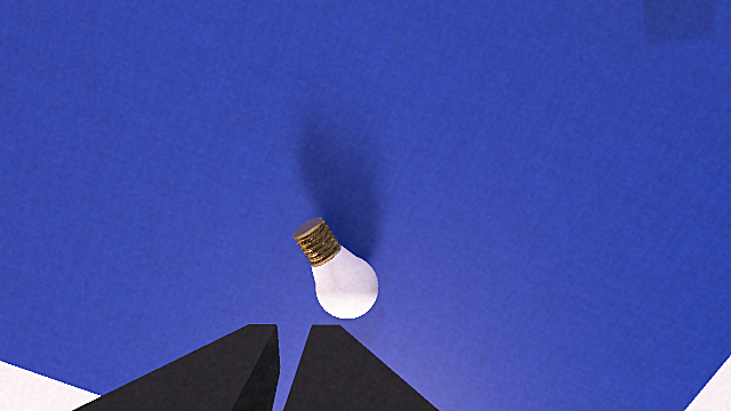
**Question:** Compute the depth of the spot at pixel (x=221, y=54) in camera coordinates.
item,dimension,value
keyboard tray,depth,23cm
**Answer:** 22.4cm

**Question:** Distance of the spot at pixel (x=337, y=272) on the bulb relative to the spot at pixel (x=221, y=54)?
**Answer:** 10.9cm

